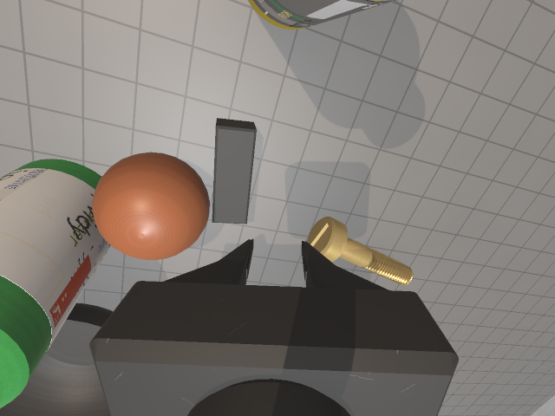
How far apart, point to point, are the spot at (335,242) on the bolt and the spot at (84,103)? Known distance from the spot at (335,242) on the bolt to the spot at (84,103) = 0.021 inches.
That 0.021 inches doesn't fit this picture. I'd estimate 6.4 inches.
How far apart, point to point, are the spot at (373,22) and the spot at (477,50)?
2.7 inches.
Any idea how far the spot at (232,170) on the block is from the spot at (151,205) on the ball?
1.9 inches.
